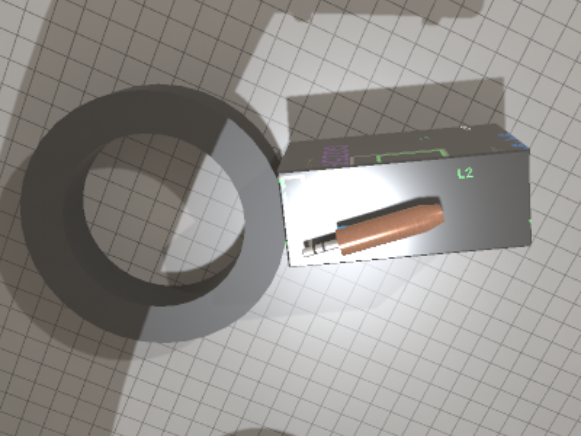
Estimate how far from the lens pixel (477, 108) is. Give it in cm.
30 cm

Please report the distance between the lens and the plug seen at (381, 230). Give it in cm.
24.6 cm

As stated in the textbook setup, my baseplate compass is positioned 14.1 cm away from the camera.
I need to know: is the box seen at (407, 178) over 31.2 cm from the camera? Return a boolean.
false

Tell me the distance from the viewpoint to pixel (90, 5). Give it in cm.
30.1 cm

